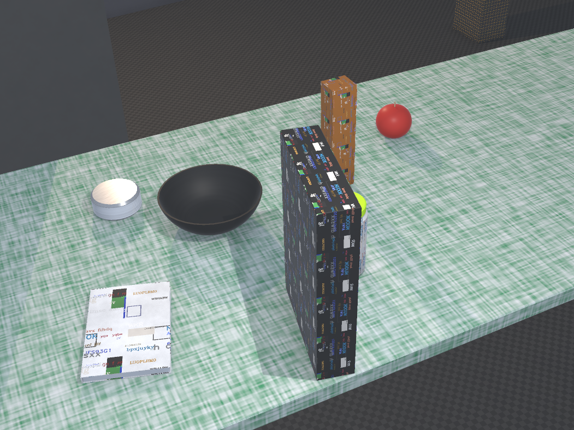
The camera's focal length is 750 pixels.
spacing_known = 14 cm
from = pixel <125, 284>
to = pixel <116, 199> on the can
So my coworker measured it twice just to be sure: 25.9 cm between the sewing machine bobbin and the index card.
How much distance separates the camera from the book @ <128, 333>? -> 80.2 cm.
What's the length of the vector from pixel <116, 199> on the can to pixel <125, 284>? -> 14 cm.
